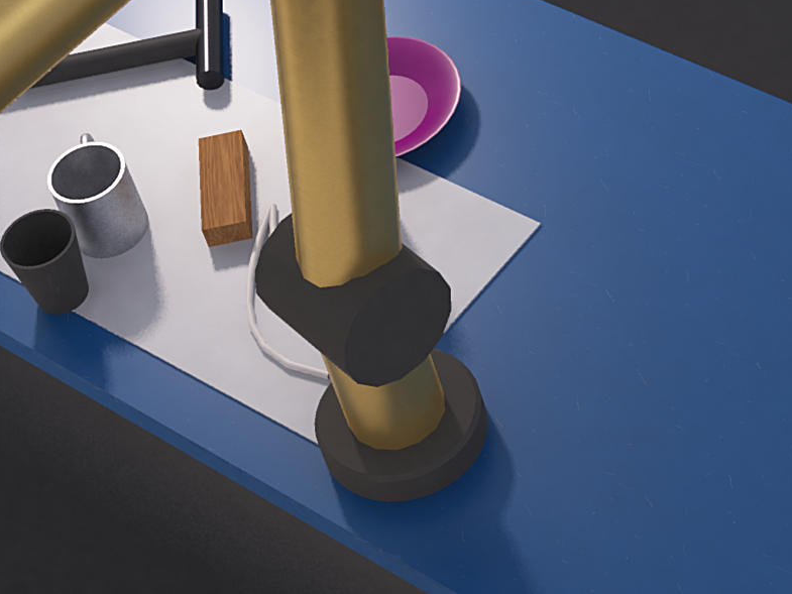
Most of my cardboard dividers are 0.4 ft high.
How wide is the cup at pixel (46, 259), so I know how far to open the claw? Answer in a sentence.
Width-wise, the cup at pixel (46, 259) comes in at 0.2 ft.
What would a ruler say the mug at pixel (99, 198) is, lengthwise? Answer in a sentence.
The overall length of the mug at pixel (99, 198) works out to 0.3 ft.
